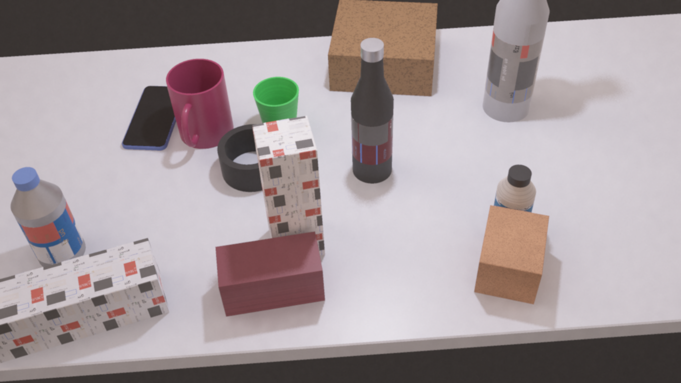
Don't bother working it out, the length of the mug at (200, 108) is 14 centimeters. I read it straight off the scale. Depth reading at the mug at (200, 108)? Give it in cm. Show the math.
Physical size ≈ 14.0 cm, as given
Edges: (190, 59), (212, 147)
Size in pixels = sqrt((212 - 190)^2 + (147 - 59)^2) = 91 px
Focal length ≈ 750 px
Depth = focal length * physical size / size in pixels = 750 * 14.0 / 91 = 115.4 cm
